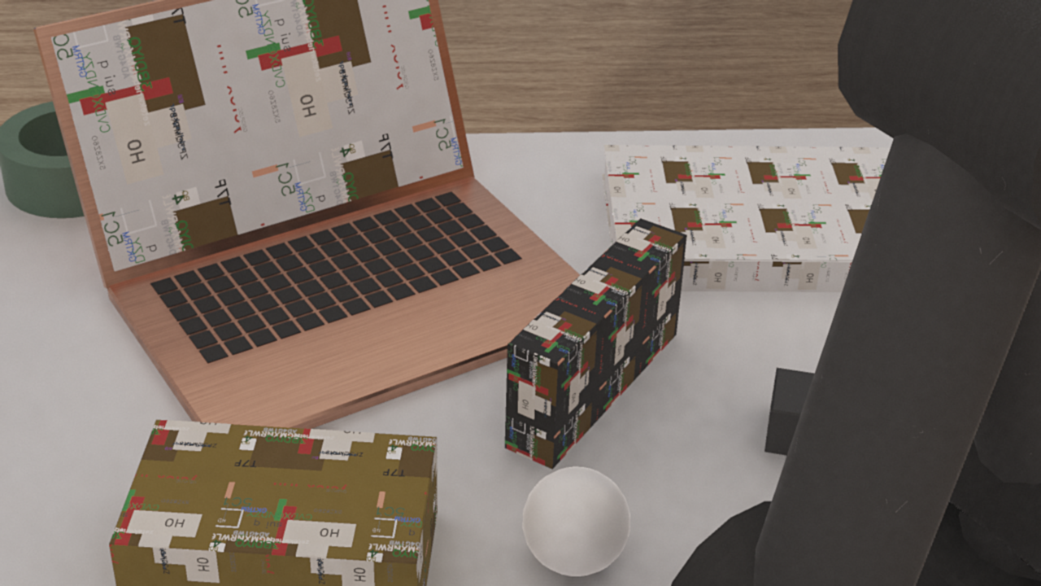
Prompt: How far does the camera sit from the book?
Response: 128 cm

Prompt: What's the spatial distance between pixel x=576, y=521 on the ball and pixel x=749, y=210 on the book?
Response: 41.5 cm

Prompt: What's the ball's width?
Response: 6.5 cm

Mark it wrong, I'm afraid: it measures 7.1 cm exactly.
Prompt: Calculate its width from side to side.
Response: 7.1 cm

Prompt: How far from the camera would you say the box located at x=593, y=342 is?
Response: 115.9 cm

